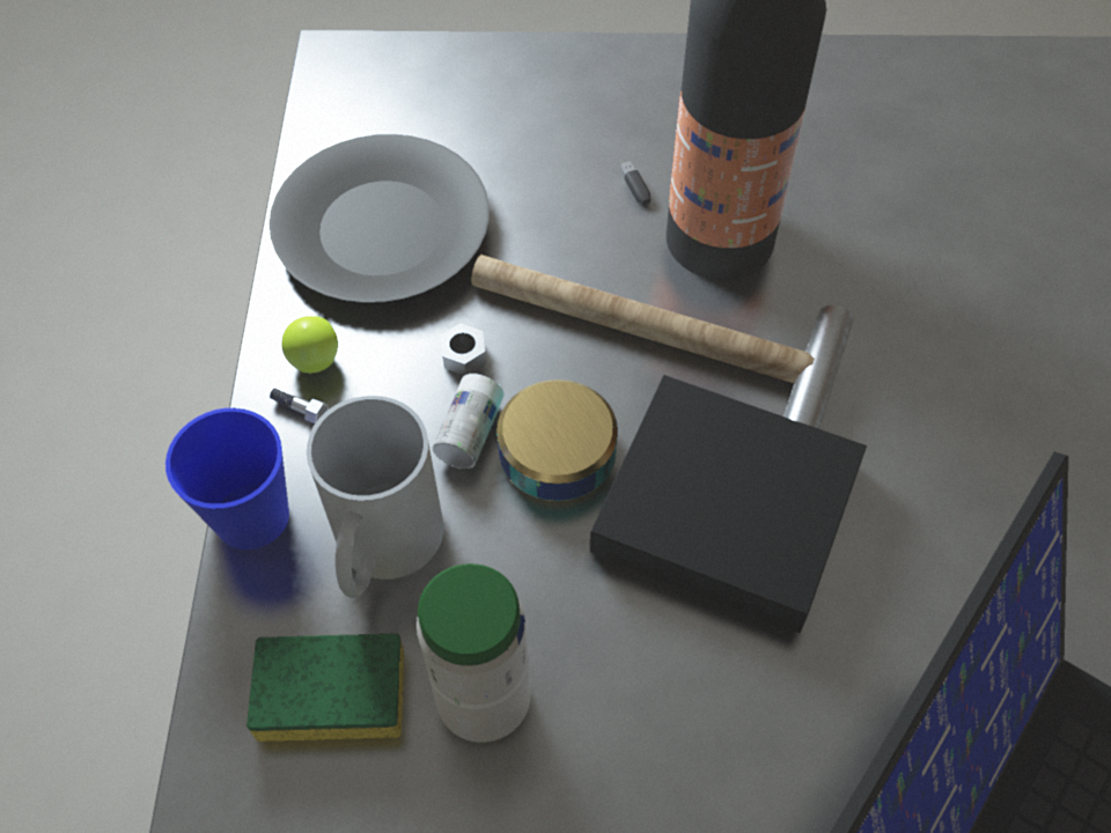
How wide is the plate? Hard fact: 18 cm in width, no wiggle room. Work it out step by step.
True size ~ 18.0 cm (your figure)
There's nothing to calculate: the width is 18.0 cm.
